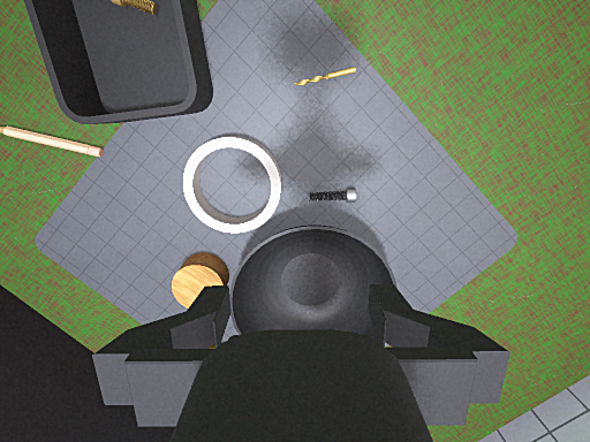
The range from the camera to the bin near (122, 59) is 29.8 centimeters.
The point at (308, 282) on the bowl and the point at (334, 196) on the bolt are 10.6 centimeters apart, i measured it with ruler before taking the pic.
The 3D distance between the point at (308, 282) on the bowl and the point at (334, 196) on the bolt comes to 10.6 centimeters.
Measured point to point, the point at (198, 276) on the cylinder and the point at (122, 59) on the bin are 21.8 centimeters apart.
